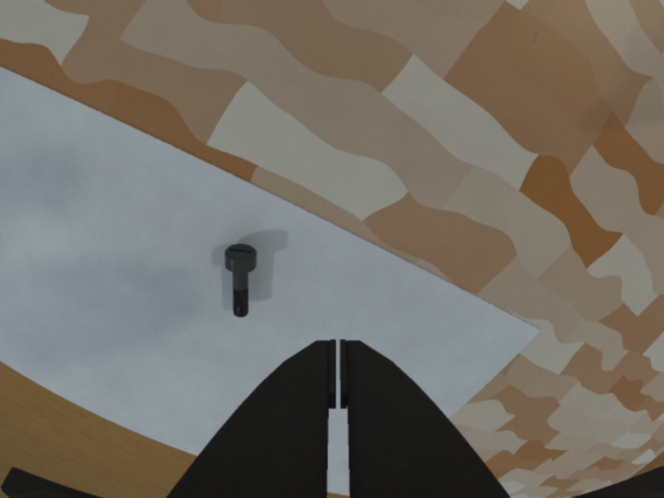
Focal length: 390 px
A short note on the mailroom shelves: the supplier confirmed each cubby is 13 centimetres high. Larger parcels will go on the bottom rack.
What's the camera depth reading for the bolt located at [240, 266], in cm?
Close to 17 centimetres.

